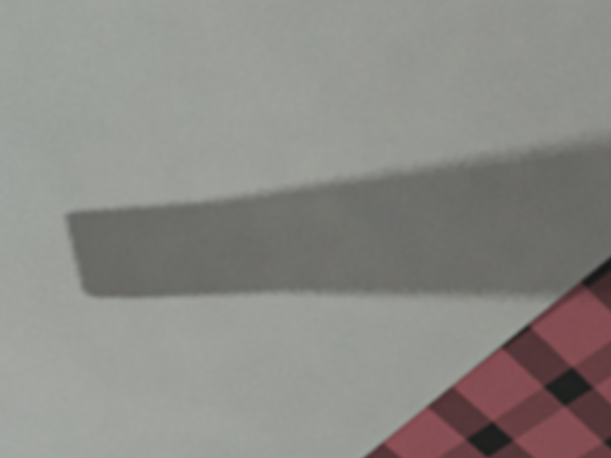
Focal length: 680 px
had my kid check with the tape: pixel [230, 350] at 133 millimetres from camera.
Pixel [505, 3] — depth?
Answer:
98 millimetres.
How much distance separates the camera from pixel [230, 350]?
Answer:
133 millimetres.
